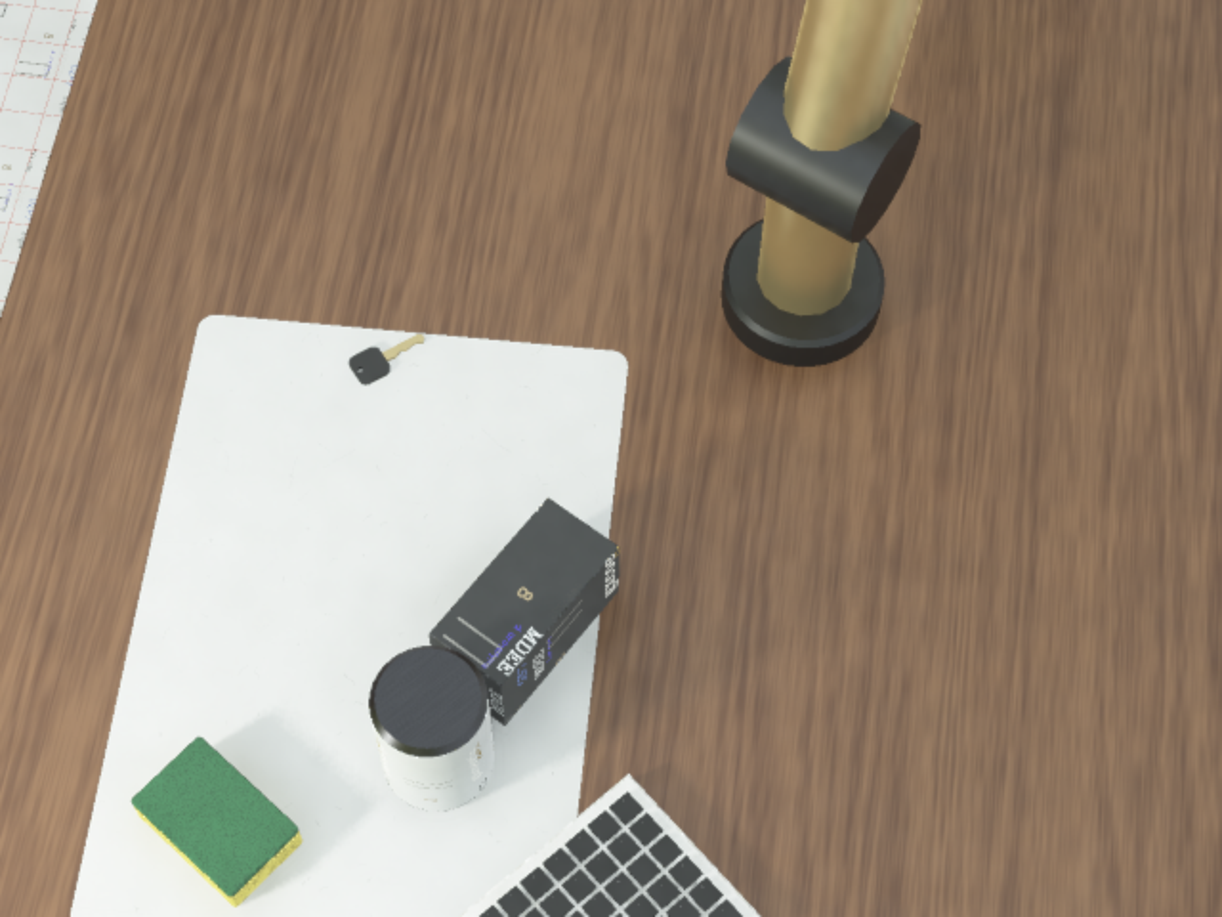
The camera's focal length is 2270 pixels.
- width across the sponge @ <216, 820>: 0.06 m
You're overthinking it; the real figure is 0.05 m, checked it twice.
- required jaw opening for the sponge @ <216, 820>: 0.05 m
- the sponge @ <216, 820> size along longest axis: 0.08 m
